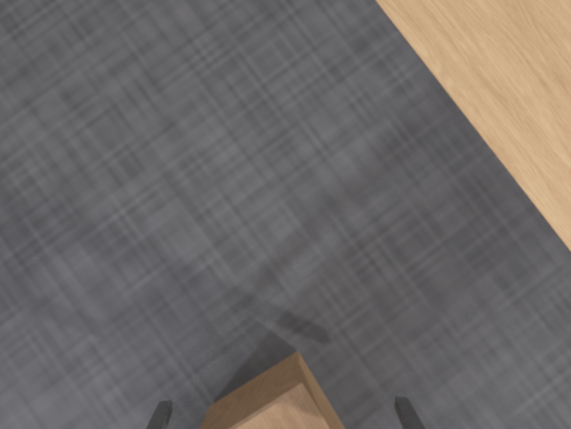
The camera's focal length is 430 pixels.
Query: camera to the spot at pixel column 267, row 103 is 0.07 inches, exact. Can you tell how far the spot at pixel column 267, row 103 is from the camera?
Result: I think there's been a mix-up: it looks like 8.1 inches, not 0.07 inches.
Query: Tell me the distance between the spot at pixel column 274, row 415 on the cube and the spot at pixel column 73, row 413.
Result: I get 4.2 inches.
